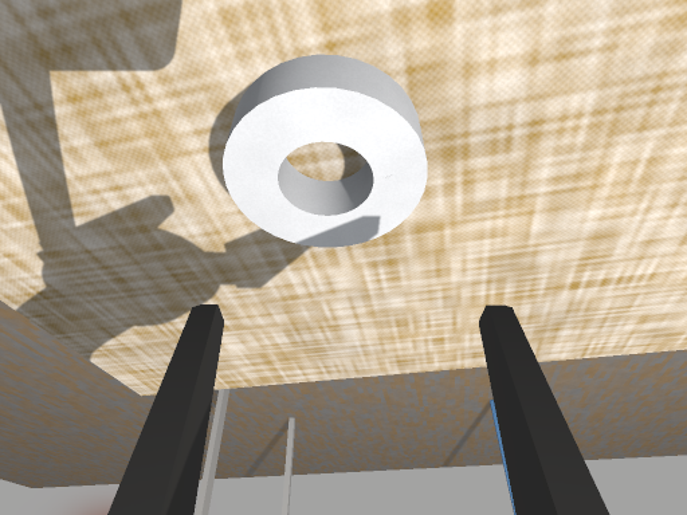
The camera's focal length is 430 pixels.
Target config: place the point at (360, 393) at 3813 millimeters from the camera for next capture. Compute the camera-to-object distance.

roughly 2743 millimeters

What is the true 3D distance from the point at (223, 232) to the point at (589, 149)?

roughly 150 millimeters

